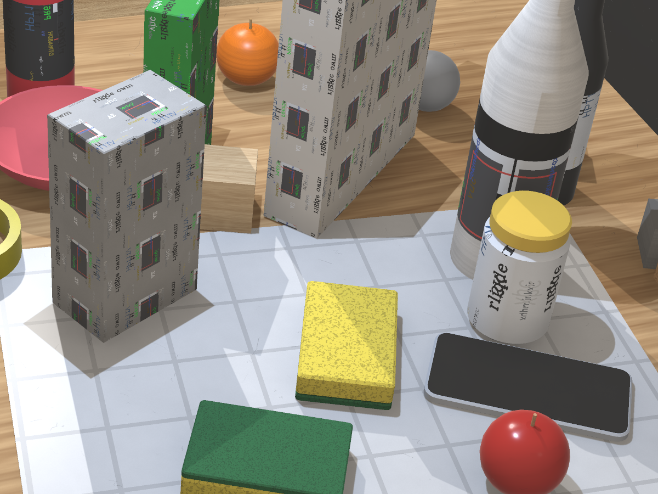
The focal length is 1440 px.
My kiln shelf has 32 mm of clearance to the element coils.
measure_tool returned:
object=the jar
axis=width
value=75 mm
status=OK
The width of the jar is 75 mm.
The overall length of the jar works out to 139 mm.
